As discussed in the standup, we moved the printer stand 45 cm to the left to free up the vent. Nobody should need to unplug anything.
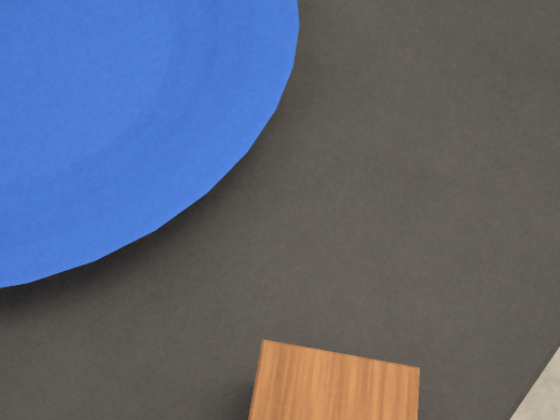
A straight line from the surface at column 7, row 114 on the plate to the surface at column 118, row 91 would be 4.7 cm long.
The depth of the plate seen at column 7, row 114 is 26.1 cm.
